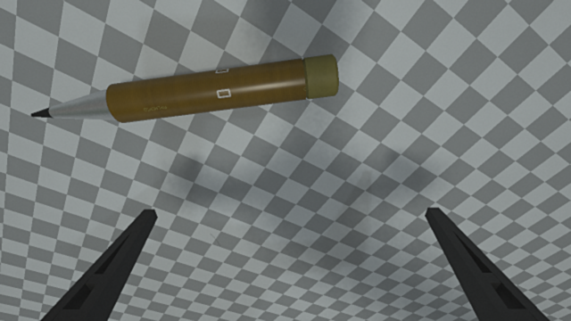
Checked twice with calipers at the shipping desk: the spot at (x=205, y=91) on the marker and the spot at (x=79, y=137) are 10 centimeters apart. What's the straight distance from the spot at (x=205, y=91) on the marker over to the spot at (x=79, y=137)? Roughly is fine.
10 centimeters
